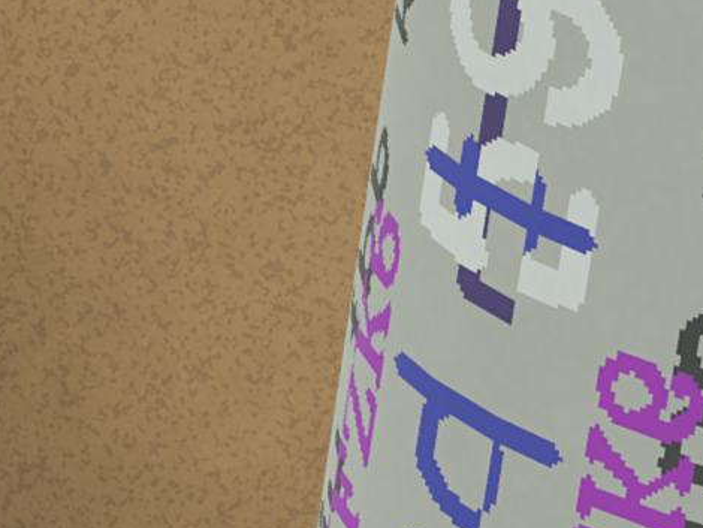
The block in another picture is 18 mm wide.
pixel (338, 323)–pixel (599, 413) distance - 226 mm
